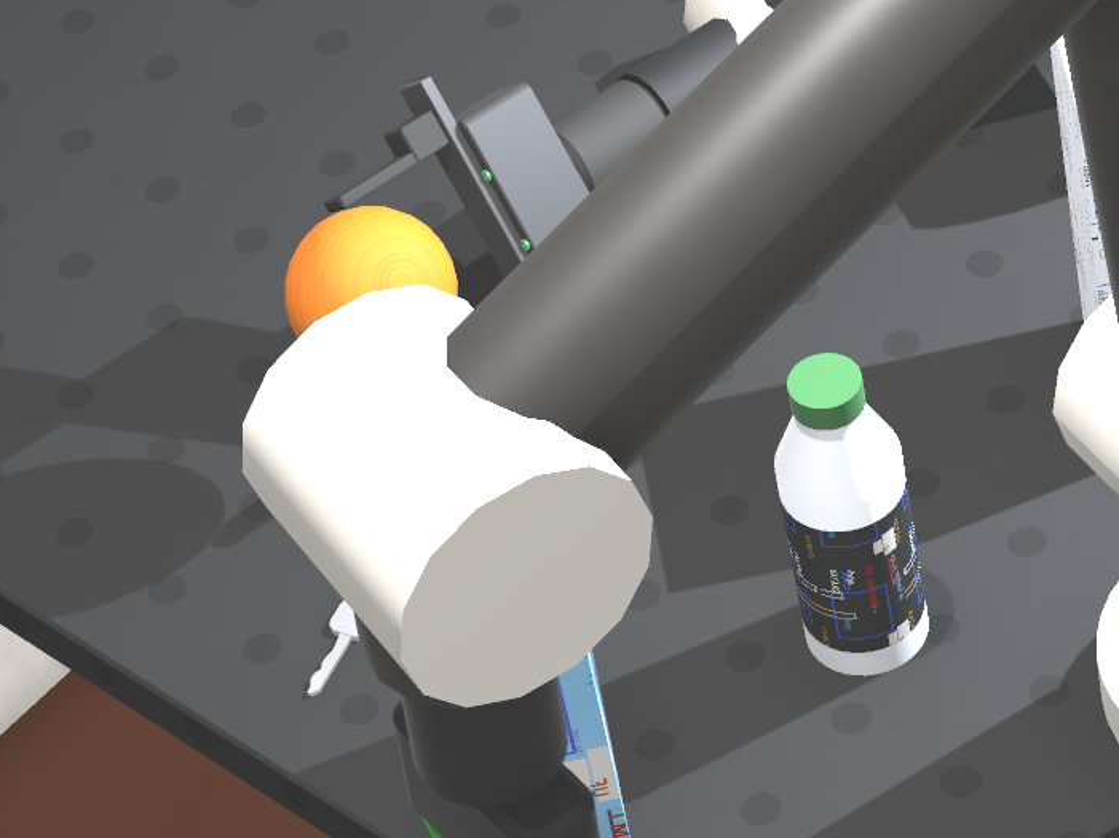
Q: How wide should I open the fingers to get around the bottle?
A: The bottle: about 0.05 m.
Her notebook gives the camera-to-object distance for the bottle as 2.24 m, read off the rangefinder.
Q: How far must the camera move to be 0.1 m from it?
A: It works out to 2.14 m.
